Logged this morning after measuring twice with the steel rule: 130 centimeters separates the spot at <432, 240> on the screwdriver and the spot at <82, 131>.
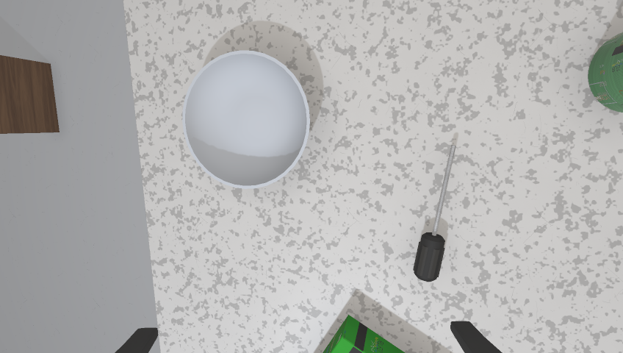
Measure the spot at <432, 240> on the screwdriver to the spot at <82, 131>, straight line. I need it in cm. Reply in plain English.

Straight line: 130 centimeters.

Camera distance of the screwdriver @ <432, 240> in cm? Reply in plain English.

That's 28.4 centimeters.

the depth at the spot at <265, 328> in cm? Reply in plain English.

That's 34.6 centimeters.

